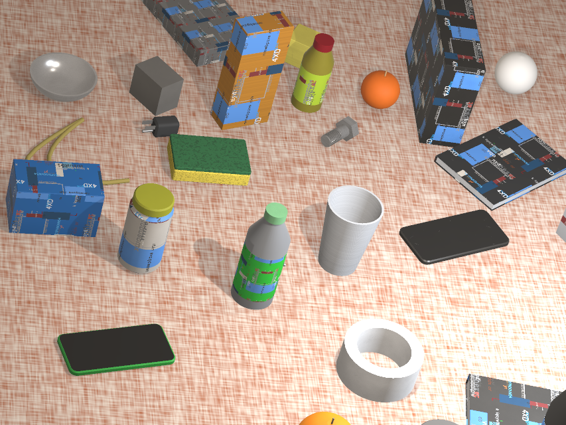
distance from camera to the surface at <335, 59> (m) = 3.69
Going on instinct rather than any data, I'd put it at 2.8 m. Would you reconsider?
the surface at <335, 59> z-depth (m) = 3.69
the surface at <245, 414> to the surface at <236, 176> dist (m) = 0.45
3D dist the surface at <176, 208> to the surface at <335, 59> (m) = 0.48
